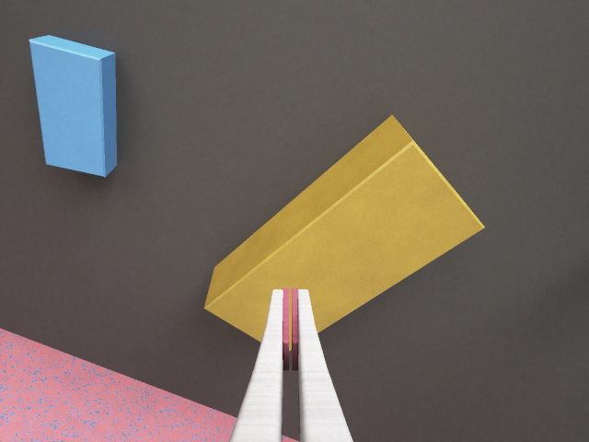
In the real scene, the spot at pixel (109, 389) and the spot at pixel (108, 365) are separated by 35 centimetres, point to point.
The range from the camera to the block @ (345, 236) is 16 centimetres.
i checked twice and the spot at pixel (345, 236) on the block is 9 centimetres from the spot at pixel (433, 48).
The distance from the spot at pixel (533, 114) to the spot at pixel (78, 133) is 21 centimetres.
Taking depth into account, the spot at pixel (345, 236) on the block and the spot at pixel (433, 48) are 9 centimetres apart.
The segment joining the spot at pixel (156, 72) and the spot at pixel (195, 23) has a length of 3 centimetres.
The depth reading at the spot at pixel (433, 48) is 15 centimetres.
